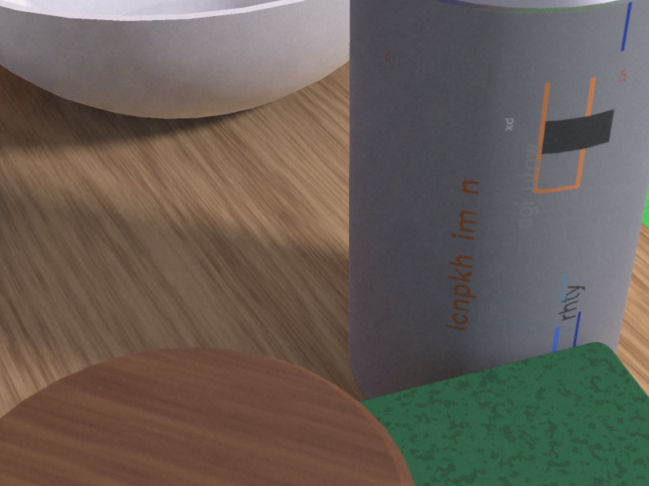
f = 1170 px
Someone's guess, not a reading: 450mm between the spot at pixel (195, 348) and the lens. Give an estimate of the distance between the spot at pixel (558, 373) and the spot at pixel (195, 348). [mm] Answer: Roughly 112mm in a straight line.
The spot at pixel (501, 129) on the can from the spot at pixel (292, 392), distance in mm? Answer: It comes to 85mm.
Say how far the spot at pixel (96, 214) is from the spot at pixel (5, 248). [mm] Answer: Looks like 29mm.
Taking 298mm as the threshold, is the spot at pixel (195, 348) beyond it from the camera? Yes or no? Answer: no
